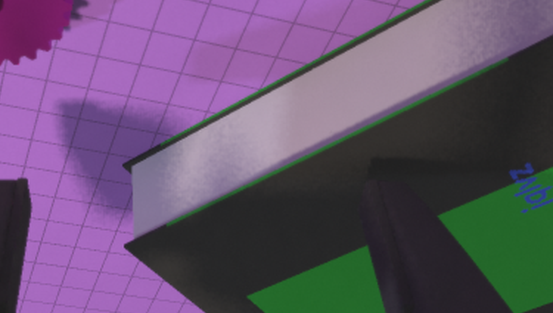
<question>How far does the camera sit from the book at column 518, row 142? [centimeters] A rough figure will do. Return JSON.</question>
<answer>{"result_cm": 17}</answer>
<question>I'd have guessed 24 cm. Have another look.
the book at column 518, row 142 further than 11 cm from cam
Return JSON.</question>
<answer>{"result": true}</answer>
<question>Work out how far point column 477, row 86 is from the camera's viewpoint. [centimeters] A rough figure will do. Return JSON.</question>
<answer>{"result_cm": 16}</answer>
